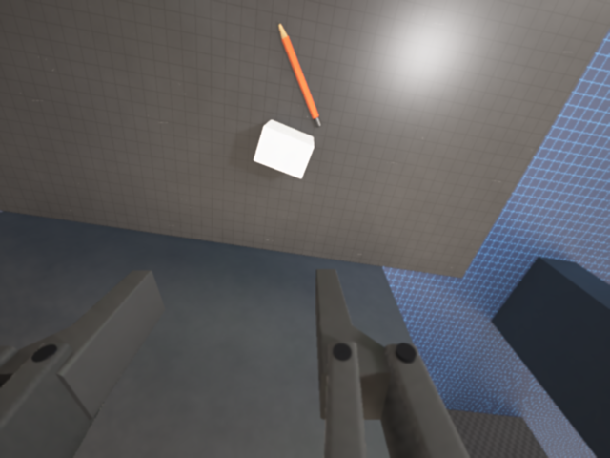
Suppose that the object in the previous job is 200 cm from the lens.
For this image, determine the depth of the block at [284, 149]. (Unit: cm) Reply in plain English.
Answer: That's 31 cm.
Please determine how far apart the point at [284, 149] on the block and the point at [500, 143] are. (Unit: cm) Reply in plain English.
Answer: They're about 30.9 cm apart.
